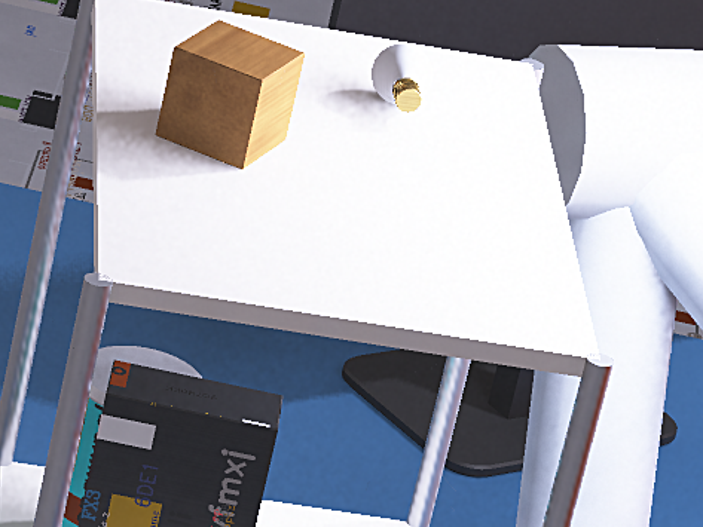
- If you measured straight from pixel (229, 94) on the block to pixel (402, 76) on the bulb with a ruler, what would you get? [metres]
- 0.13 m
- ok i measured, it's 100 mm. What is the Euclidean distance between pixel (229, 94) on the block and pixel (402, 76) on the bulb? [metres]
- 0.1 m
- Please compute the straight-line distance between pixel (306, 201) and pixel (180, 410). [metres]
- 0.1 m
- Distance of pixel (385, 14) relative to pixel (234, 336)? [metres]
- 0.29 m
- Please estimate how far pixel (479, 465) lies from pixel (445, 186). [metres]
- 0.77 m
